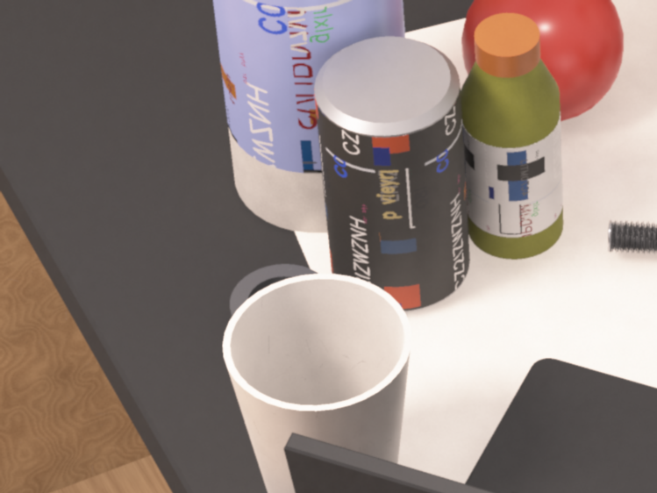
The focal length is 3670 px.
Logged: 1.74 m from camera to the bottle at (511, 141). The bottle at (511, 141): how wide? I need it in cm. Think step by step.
Depth = 174.0 cm, as given
Edges: (463, 138), (560, 134)
Size in the image = √((560 - 463)² + (138 - 134)²) = 97 px
Real size = depth · size in the image / focal length = 174.0 · 97 / 3670 = 4.6 cm
